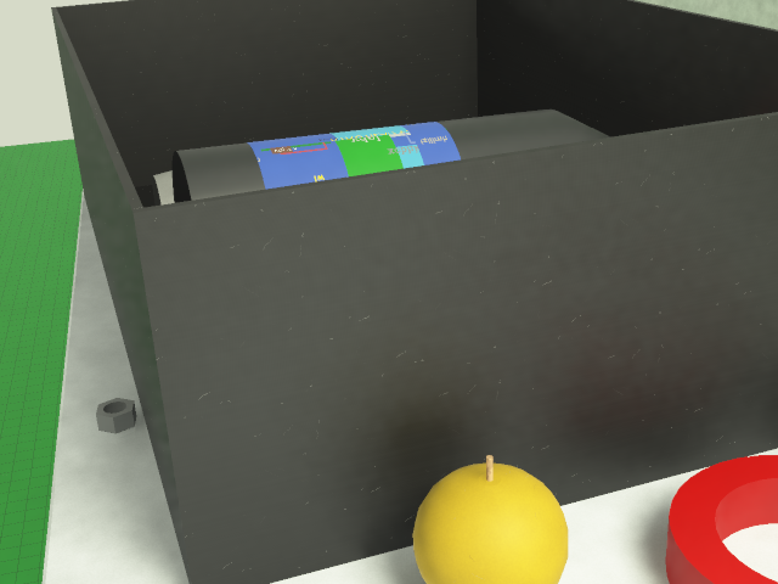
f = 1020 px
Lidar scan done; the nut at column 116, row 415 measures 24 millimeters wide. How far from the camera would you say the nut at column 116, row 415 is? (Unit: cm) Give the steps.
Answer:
True span = 2.4 cm, as given
Opposite edges: (96, 416), (135, 416)
Span in pixels = 135 - 96 = 39 px
Distance from the camera = focal length · true span / span in pixels = 1020 · 2.4 / 39 = 62.8 cm
